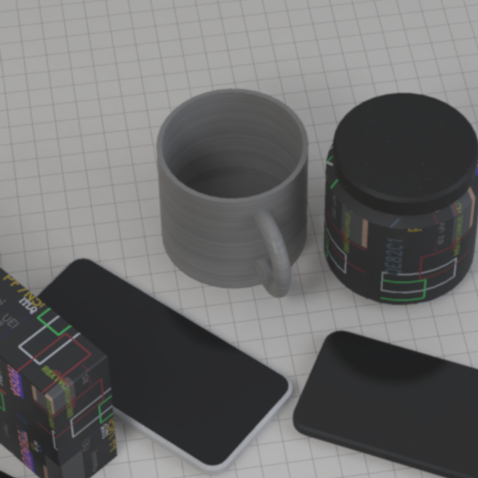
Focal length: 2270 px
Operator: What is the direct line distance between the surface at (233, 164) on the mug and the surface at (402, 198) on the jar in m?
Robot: About 0.15 m
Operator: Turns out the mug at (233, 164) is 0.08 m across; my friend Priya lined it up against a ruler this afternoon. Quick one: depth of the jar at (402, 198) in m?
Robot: About 1.18 m
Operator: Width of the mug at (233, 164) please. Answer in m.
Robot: 0.08 m
